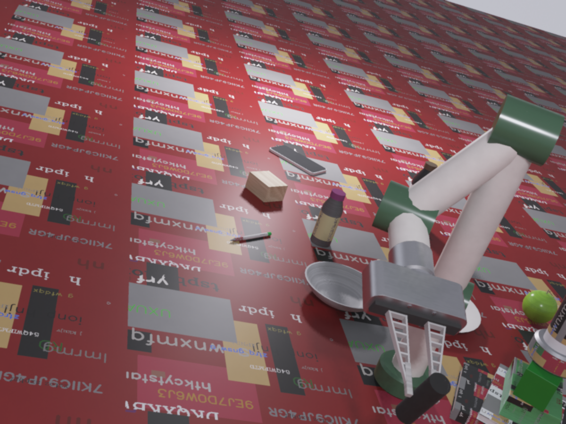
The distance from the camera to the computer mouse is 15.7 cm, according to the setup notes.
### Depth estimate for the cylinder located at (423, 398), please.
85.3 cm

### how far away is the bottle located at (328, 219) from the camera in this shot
155.8 cm

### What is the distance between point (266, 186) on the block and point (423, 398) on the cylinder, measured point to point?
88.8 cm

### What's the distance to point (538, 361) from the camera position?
116.9 cm

